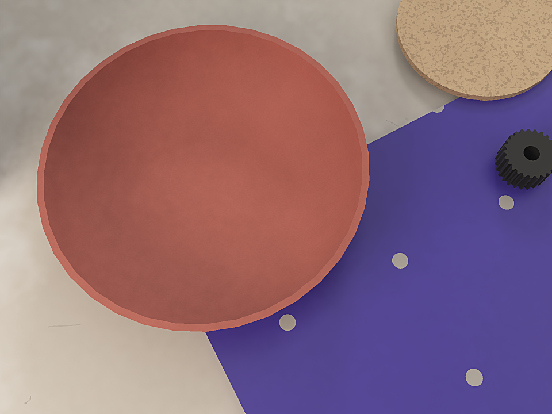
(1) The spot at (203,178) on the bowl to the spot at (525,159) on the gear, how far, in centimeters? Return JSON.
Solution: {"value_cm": 15.2}
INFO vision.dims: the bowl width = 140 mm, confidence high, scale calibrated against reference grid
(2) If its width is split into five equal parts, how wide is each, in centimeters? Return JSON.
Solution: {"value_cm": 2.8}
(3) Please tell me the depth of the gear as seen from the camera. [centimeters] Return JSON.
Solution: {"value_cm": 27.8}
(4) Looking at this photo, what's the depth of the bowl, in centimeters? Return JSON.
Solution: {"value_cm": 28.9}
